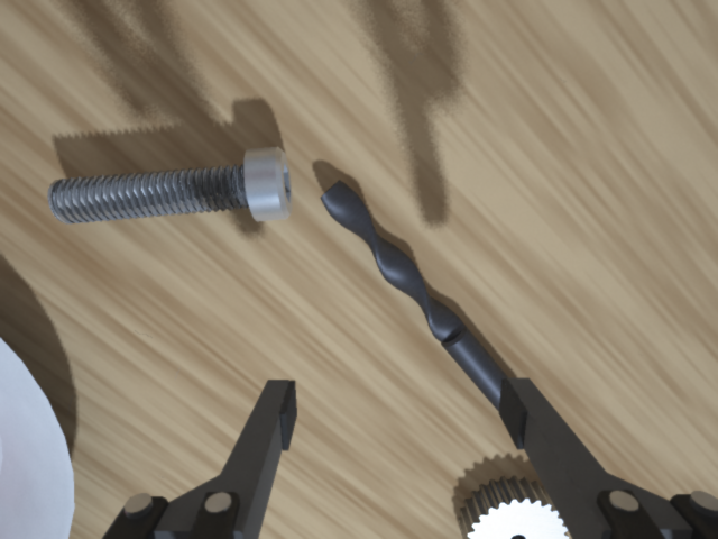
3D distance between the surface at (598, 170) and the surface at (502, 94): 0.048 metres
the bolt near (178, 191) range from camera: 0.141 metres
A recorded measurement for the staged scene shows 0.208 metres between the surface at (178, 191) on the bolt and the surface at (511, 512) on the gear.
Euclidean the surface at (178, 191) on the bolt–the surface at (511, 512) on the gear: 0.208 metres
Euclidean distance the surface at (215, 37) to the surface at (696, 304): 0.237 metres
